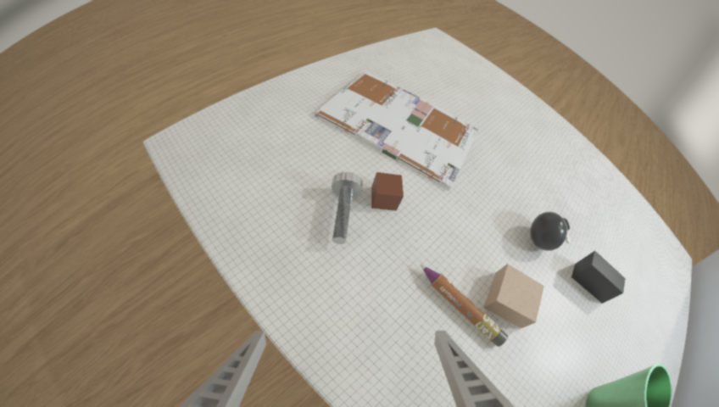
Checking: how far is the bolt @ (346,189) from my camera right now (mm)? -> 377
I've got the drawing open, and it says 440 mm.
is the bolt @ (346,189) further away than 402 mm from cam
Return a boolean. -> true
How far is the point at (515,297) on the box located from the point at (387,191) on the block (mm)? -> 233
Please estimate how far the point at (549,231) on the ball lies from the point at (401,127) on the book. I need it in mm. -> 312
